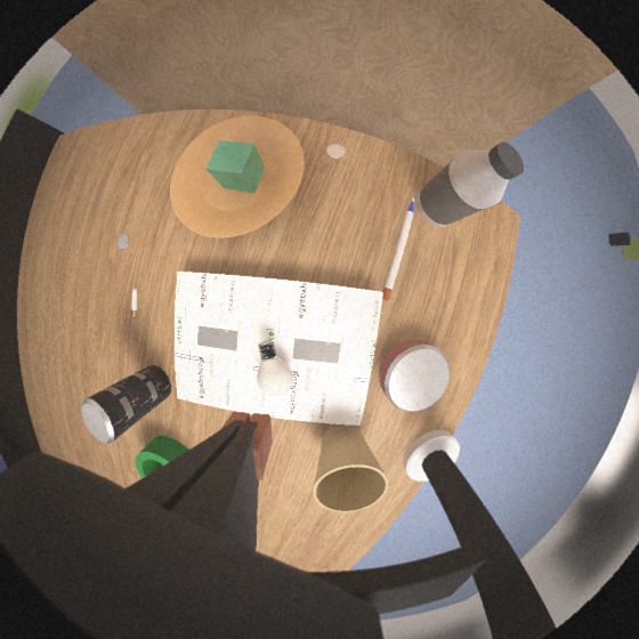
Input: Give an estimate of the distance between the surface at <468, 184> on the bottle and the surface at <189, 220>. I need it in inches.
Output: 11.6 in
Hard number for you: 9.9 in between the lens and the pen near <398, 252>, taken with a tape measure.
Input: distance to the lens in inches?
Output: 9.9 in
